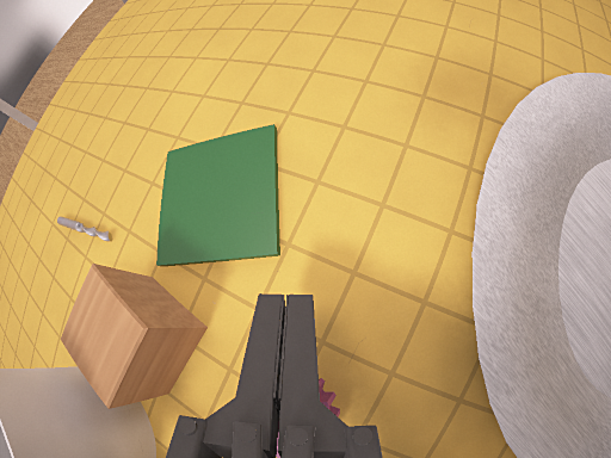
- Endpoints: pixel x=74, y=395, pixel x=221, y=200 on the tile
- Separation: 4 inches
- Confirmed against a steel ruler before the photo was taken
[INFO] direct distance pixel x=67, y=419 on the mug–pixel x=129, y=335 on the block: 2 inches.
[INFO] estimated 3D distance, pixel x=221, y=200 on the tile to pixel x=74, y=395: 4 inches.
